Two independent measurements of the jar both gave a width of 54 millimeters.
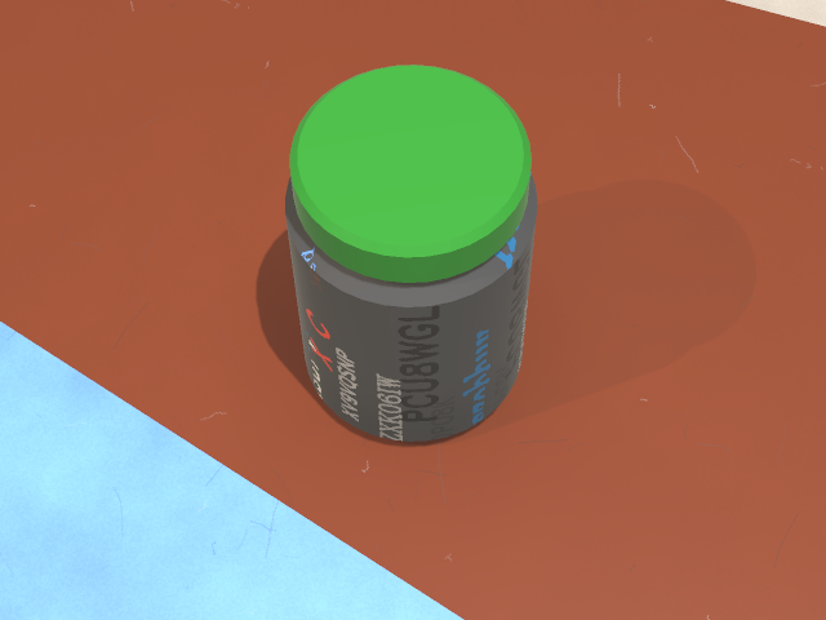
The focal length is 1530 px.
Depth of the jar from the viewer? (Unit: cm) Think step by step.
True size = 5.4 cm (as stated)
Endpoints: (290, 240), (530, 264)
Size in the image = sqrt((530 - 290)^2 + (264 - 240)^2) = 241 px
Depth = focal length * true size / size in the image = 1530 * 5.4 / 241 = 34.3 cm
